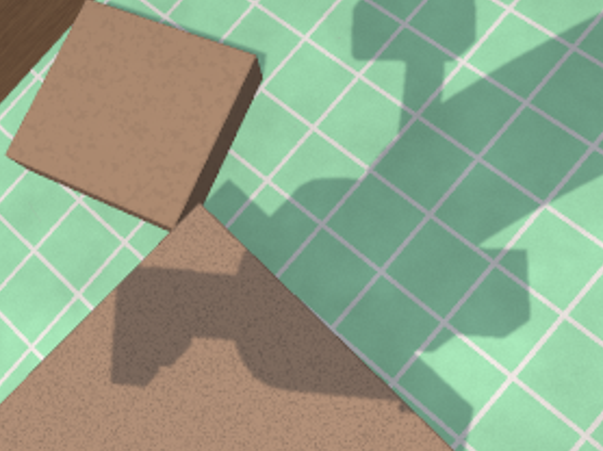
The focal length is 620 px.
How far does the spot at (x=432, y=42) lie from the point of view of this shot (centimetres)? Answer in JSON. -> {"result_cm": 30.8}
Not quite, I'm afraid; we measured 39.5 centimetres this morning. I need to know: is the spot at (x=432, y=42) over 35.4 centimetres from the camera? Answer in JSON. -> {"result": true}
